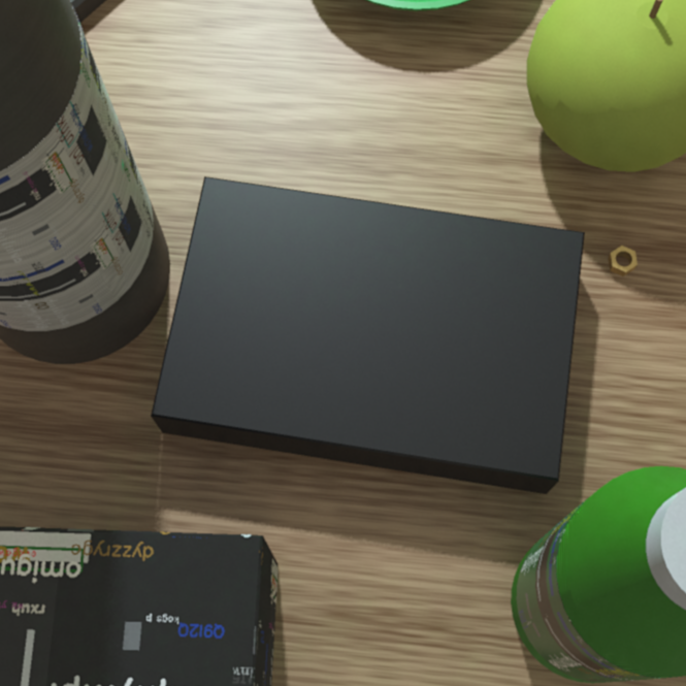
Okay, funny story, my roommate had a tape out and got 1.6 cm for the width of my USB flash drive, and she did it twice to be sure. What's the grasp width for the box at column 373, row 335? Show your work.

Depth ≈ 40.3 cm
Edges: (352, 462), (392, 204)
Apparent size = √((392 - 352)² + (462 - 204)²) = 261 px
Focal length ≈ 1110 px
Physical size = depth × apparent size / focal length = 40.3 × 261 / 1110 = 9.5 cm
